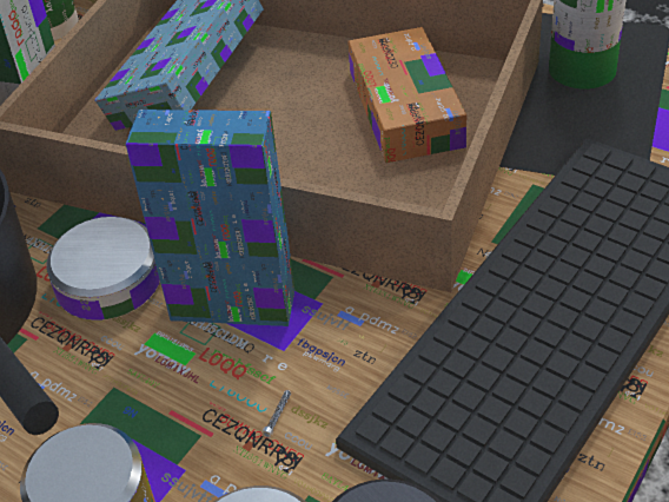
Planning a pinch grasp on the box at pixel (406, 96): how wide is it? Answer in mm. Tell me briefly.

That'd be about 77 mm.

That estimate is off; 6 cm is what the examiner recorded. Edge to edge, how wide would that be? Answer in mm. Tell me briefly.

60 mm wide.

